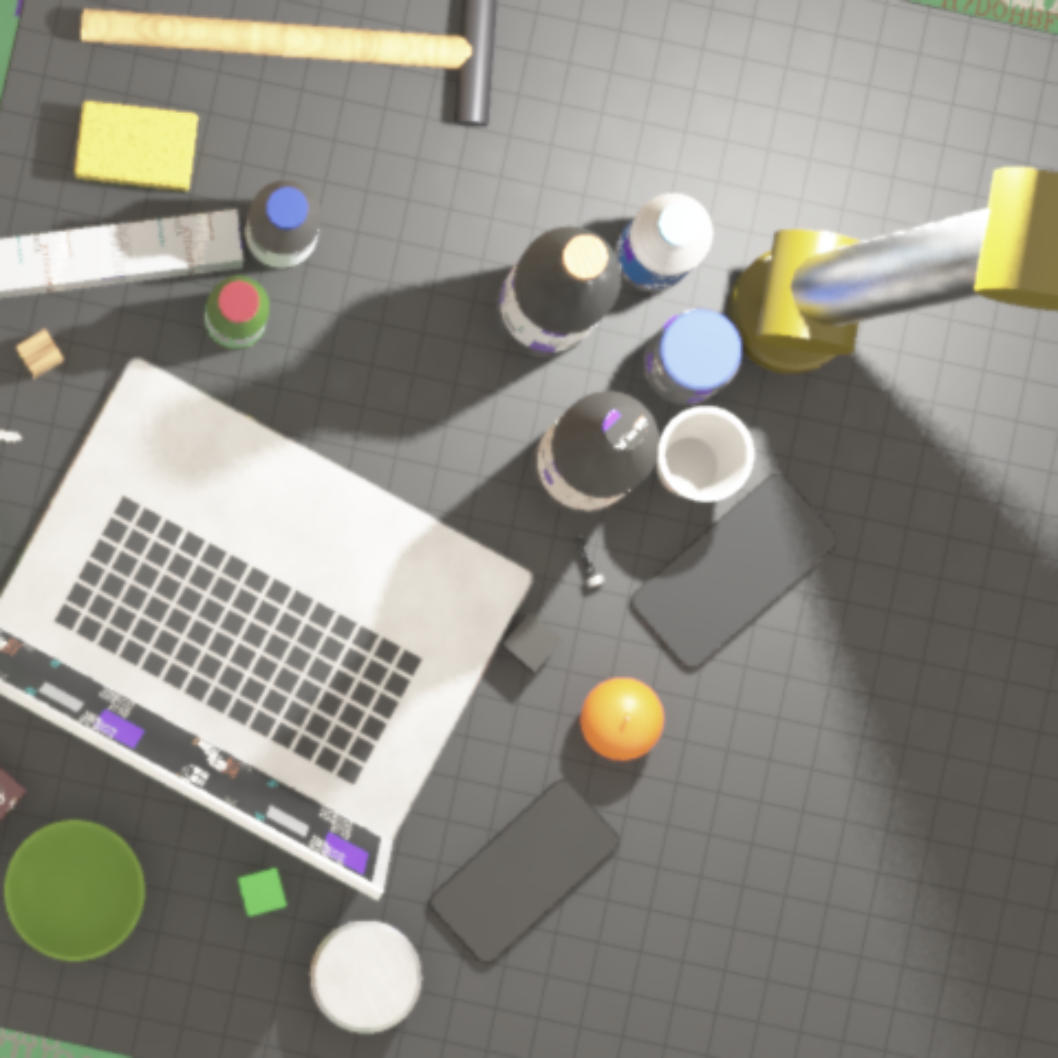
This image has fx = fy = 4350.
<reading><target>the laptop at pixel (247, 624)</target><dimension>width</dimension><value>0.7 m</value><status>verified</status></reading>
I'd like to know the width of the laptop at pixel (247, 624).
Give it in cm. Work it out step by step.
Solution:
Actual size = 70.0 cm (your figure)
There's nothing to calculate: the width is 70.0 cm.
